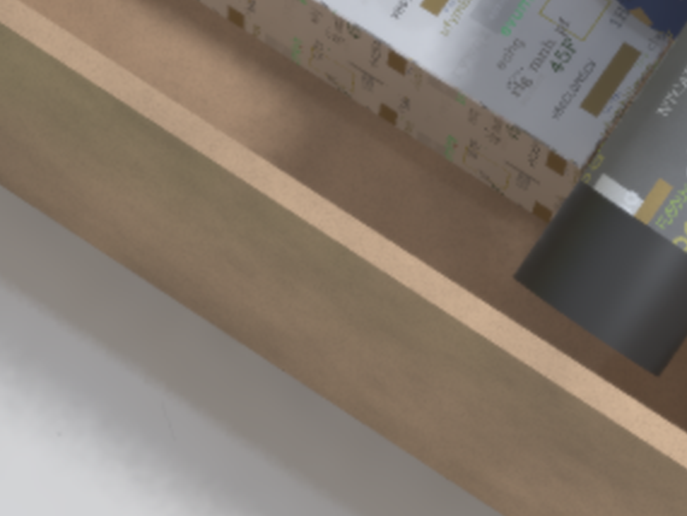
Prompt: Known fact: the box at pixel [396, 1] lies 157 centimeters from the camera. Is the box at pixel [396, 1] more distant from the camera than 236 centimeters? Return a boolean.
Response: False

